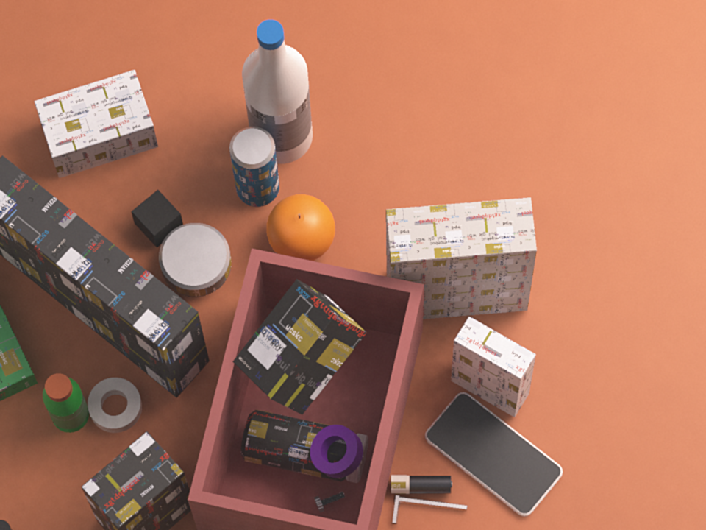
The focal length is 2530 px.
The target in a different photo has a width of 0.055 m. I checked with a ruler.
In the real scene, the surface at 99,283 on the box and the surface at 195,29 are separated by 0.4 m, point to point.
